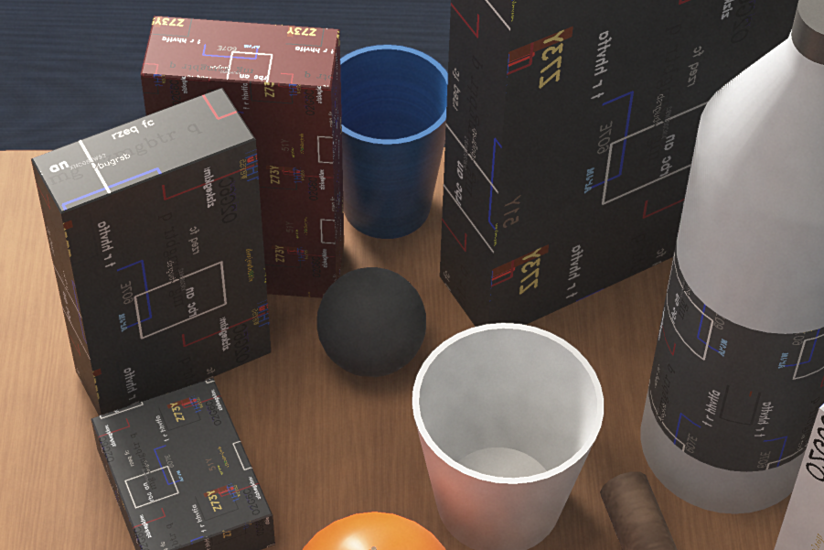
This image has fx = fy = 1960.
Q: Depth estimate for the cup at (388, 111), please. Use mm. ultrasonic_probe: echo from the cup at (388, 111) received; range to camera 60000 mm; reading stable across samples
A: It looks closer to 1079 mm, so I'd double-check that 60000 mm.
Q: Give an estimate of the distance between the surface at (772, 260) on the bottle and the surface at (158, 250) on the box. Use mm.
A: 291 mm
